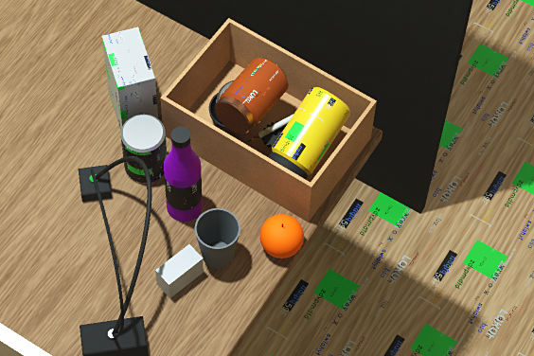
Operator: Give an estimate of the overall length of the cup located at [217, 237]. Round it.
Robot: 0.1 m
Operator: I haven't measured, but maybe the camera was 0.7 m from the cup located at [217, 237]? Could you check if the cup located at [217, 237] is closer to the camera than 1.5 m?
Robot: no
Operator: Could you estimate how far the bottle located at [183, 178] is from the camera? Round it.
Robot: 2.3 m
